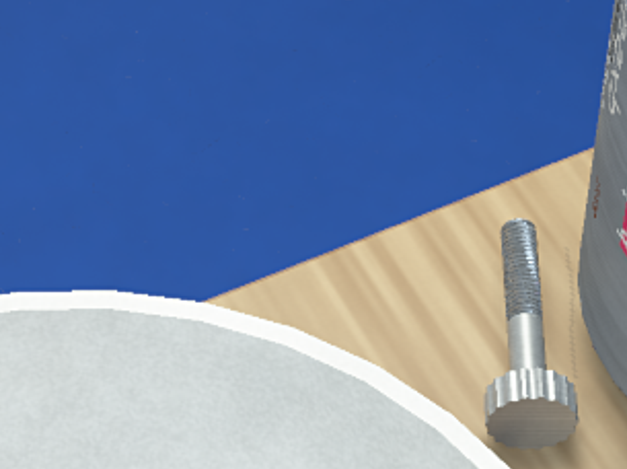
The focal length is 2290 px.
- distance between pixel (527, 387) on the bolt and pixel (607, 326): 1.7 centimetres.
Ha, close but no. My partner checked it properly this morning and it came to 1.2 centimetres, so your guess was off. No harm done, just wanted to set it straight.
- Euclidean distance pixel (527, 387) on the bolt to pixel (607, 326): 1.2 centimetres.
